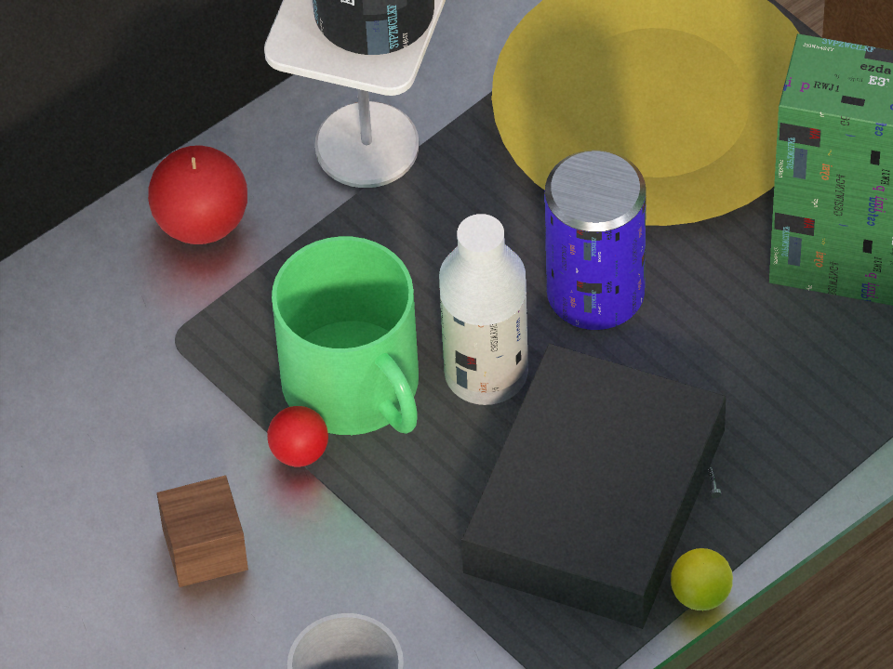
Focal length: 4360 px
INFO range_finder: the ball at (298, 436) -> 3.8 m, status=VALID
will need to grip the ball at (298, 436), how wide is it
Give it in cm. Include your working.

Depth ≈ 380.0 cm (your figure)
Edges: (267, 436), (327, 436)
Size in pixels = 327 - 267 = 60 px
Actual size = depth × size in pixels / focal length = 380.0 × 60 / 4360 = 5.2 cm
